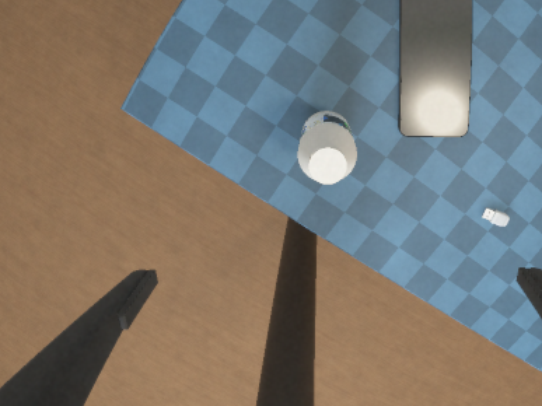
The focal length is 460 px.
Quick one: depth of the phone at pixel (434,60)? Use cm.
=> 43 cm
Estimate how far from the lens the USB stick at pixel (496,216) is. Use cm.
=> 47.7 cm
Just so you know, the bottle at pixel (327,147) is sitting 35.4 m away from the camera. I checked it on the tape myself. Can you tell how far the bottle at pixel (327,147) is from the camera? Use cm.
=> That 35.4 m doesn't fit this picture. I'd estimate 35.4 cm.
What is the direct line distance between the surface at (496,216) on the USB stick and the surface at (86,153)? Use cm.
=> 128.6 cm
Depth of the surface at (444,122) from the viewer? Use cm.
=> 45 cm
